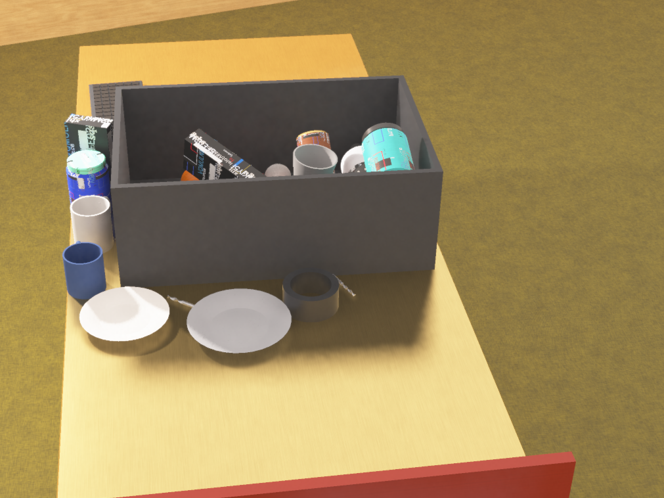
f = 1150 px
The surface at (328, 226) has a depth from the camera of 7 feet.
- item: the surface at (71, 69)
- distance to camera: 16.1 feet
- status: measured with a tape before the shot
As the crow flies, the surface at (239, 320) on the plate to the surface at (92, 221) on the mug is 1.2 feet.
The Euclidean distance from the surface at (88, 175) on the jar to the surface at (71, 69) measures 9.1 feet.
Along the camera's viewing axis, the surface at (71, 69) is 16.1 feet out.
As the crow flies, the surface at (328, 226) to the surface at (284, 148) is 1.3 feet.
